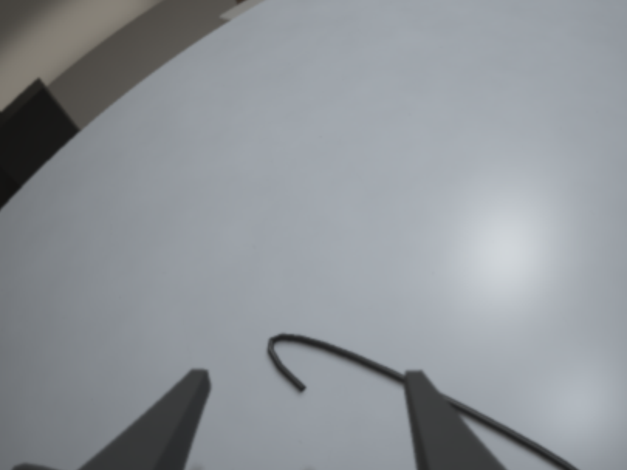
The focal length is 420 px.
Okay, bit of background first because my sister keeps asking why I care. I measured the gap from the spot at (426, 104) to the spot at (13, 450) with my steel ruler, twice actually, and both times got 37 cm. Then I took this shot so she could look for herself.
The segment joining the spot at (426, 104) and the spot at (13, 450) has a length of 37 cm.
